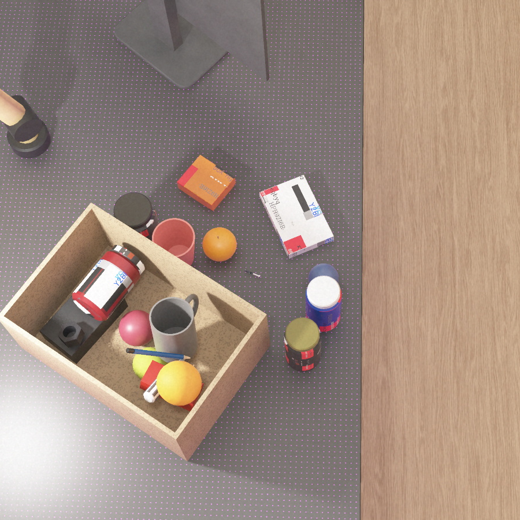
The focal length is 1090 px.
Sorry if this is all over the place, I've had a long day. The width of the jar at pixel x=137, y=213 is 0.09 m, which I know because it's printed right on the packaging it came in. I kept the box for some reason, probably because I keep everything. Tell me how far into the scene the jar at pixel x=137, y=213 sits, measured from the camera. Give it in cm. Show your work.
Real size ≈ 9.0 cm, as given
Endpoints: (118, 199), (157, 224)
Size in the image = √((157 − 118)² + (224 − 199)²) = 46 px
Distance = focal length × real size / size in the image = 1090 × 9.0 / 46 = 213.3 cm
